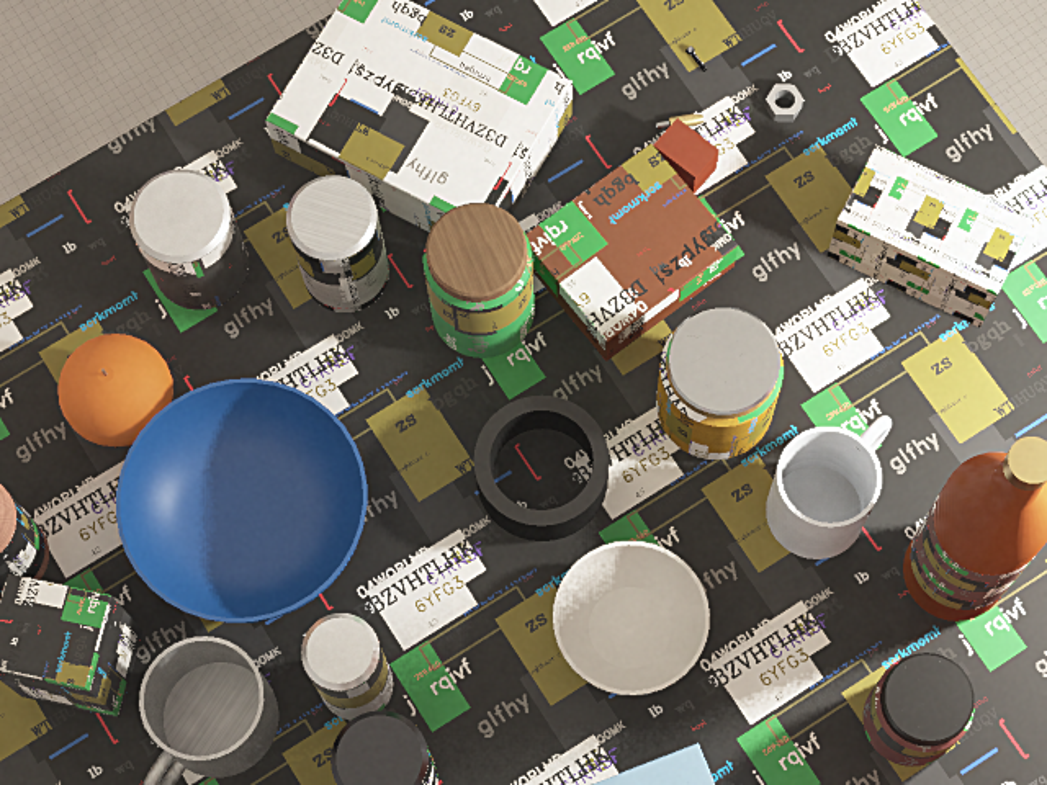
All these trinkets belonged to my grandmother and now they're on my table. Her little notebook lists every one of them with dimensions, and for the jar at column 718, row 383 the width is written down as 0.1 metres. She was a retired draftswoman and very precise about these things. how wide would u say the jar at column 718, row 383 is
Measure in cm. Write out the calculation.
Physical span ≈ 10.0 cm (your figure)
No estimate is needed, so the answer is 10.0 cm.
